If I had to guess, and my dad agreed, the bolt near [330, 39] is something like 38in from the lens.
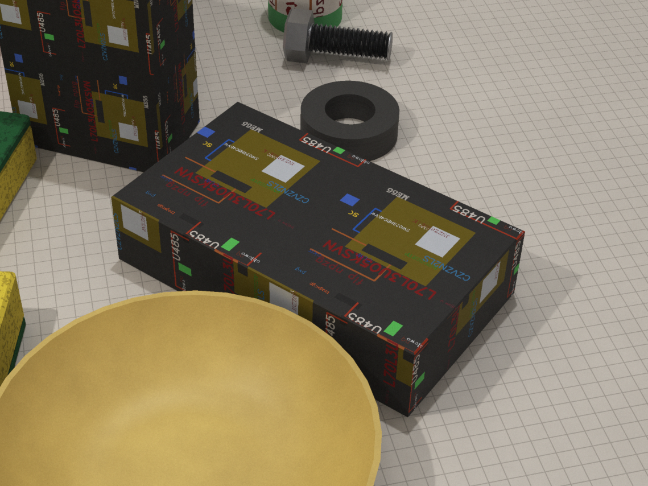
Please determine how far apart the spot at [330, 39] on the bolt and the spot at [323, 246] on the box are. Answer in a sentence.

The distance is about 9.4in.

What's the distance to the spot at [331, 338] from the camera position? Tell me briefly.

Estimated at 23.1in.

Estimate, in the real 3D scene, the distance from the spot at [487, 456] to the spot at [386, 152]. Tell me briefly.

About 9.4in apart.

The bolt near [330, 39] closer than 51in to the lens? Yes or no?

yes

